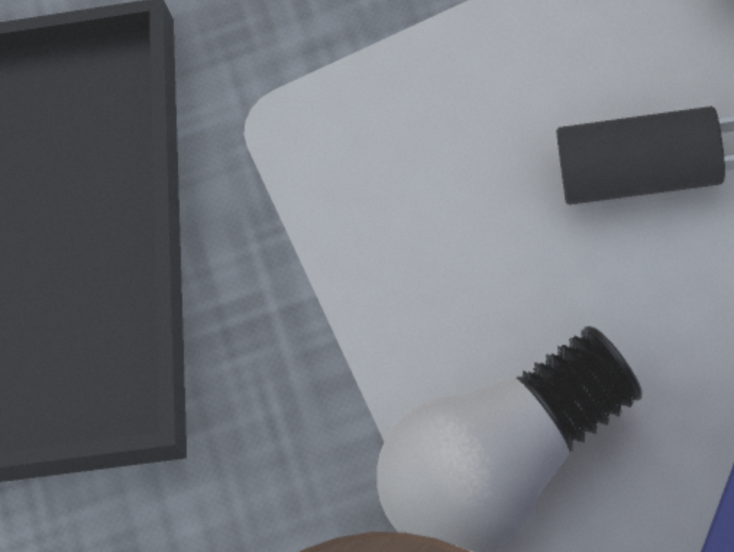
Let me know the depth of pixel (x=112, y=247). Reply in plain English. 50.5 cm from the camera.
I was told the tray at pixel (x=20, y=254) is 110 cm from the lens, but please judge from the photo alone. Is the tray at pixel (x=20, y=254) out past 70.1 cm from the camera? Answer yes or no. No
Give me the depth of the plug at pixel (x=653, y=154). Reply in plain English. Depth: 46.7 cm.
